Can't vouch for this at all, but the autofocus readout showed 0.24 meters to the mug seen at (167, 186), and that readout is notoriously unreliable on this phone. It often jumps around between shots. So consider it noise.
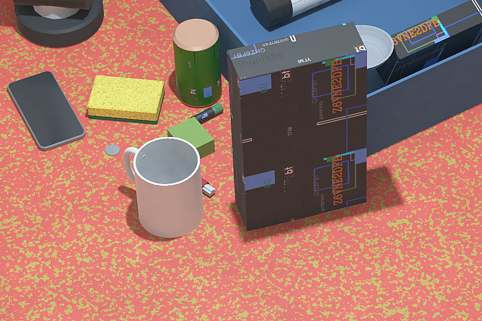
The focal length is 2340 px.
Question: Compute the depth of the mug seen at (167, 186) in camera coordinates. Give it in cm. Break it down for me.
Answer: Physical size ≈ 13.9 cm
Endpoints: (155, 138), (183, 235)
Size in the image = √((183 - 155)² + (235 - 138)²) = 101 px
Depth = focal length × physical size / size in the image = 2340 × 13.9 / 101 = 322.0 cm
